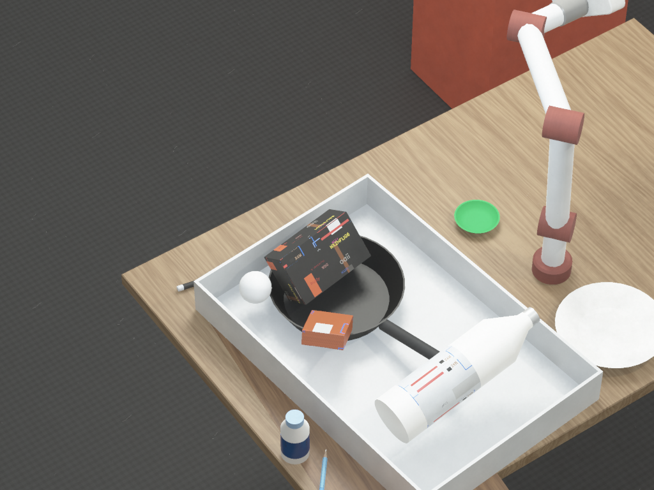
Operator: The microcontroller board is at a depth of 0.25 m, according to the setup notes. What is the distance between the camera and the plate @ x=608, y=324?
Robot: Its depth is about 3.92 m.
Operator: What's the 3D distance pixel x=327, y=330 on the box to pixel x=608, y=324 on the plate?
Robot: That's roughly 0.51 m.
